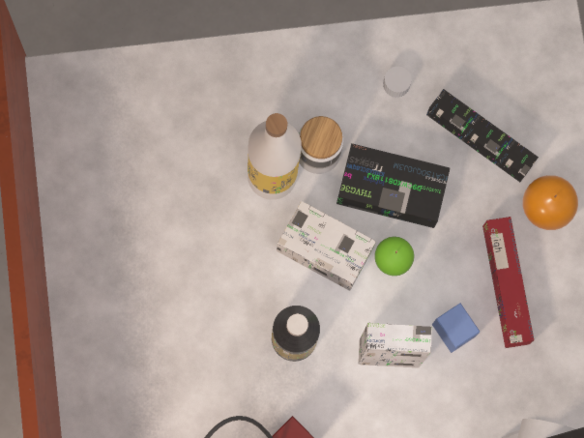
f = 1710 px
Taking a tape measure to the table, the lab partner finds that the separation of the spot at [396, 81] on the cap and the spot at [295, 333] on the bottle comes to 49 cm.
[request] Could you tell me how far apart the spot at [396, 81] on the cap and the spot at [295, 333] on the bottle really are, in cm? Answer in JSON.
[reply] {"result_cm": 49}
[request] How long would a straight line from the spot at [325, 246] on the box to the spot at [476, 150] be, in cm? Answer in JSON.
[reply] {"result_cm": 32}
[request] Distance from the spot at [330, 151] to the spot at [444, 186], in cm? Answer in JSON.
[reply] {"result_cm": 20}
